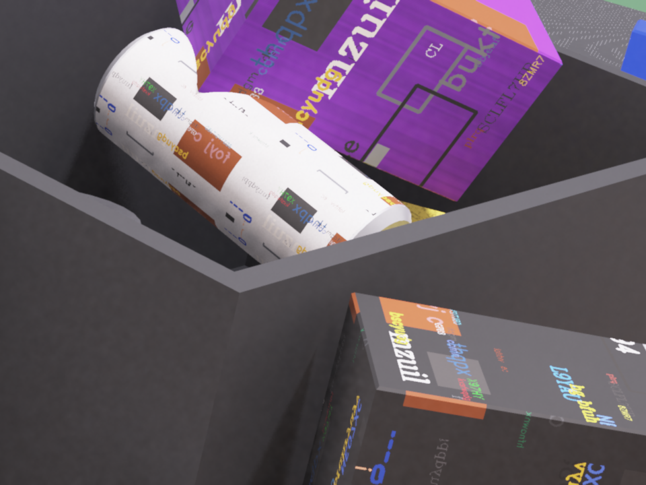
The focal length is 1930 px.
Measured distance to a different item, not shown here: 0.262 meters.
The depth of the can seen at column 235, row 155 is 0.746 meters.
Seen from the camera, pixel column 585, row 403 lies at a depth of 0.527 meters.
